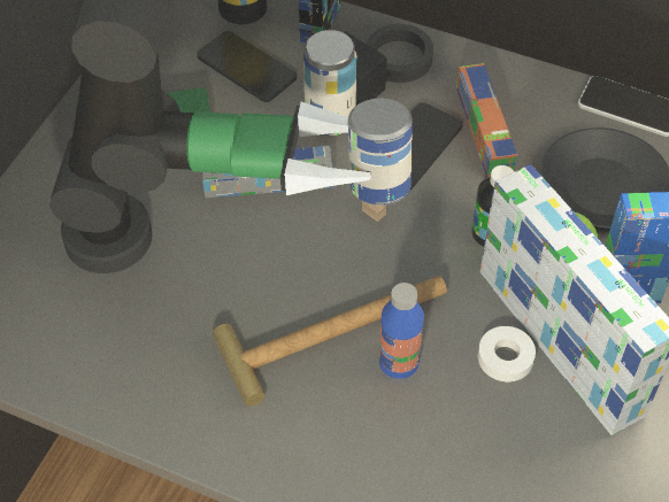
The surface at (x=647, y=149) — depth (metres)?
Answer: 1.7 m
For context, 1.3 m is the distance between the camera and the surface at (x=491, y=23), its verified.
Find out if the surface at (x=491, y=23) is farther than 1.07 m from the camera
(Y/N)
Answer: Y
